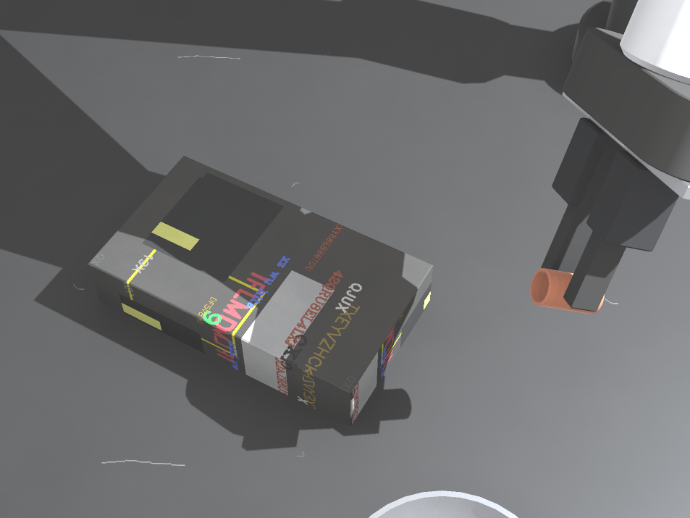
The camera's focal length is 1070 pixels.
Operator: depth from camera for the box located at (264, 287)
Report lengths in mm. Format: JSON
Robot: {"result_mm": 612}
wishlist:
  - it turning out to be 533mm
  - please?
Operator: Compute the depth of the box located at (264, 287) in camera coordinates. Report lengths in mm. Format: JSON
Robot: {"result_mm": 612}
